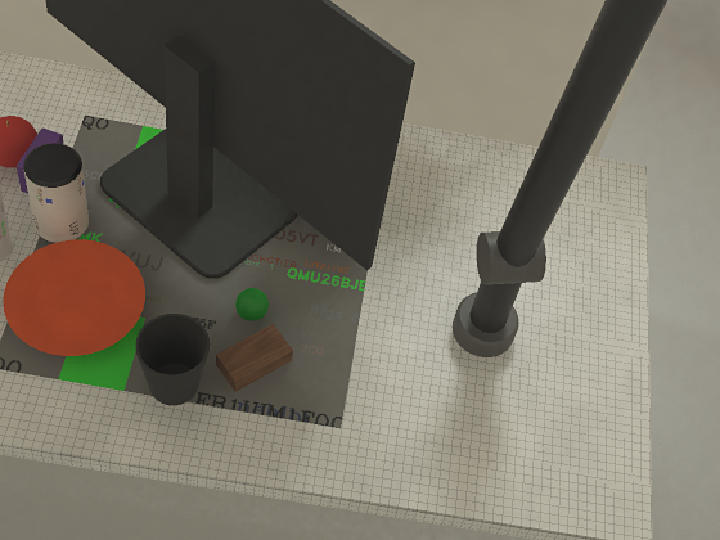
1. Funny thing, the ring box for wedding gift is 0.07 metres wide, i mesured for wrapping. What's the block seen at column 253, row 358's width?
Approximately 0.05 metres
